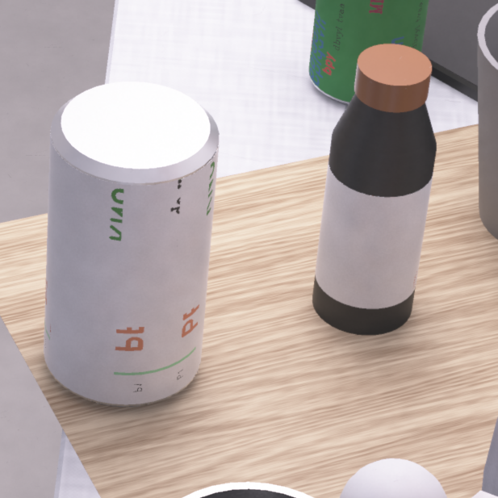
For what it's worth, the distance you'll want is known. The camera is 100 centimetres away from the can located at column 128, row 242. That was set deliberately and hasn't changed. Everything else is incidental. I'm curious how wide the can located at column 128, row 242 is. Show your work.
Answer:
Depth ≈ 100.0 cm (from the question)
Endpoints: (47, 241), (209, 247)
Size in the image = √((209 − 47)² + (247 − 241)²) = 162 px
Focal length ≈ 2450 px
Physical size = depth × size in the image / focal length = 100.0 × 162 / 2450 = 6.6 cm
